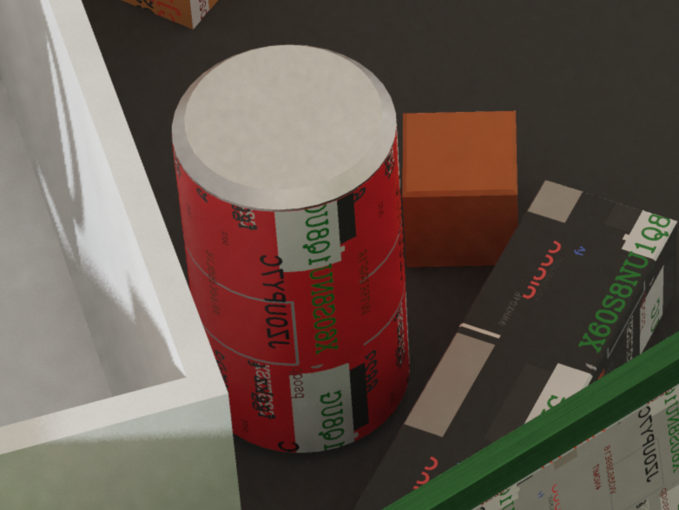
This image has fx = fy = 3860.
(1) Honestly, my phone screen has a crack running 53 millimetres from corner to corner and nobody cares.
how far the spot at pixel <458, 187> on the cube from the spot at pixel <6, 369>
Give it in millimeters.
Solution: 155
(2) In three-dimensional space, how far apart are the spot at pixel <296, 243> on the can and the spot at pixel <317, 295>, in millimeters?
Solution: 25
